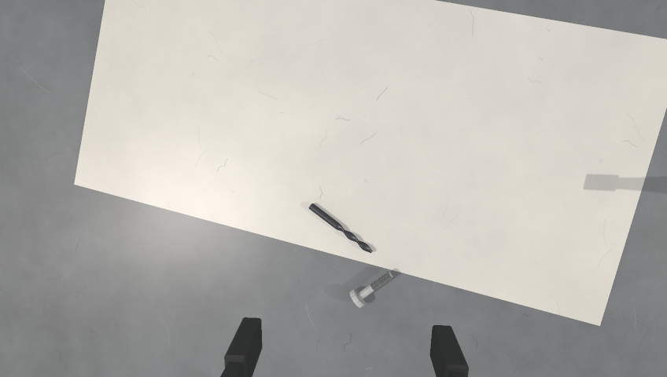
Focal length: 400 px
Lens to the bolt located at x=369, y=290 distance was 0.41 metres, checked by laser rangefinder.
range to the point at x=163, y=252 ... 0.46 metres
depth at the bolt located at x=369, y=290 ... 0.41 metres
